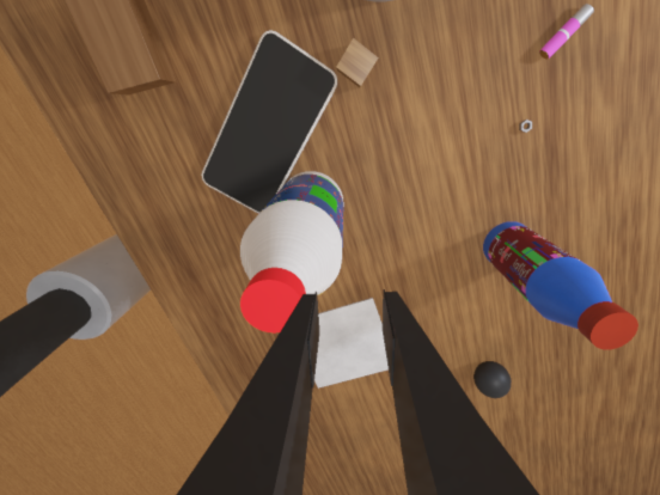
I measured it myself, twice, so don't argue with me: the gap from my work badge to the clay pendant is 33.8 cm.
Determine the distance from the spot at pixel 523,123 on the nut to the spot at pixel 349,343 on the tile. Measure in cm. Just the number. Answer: 30.3
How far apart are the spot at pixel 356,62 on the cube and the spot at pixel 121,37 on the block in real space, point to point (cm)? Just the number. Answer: 18.6
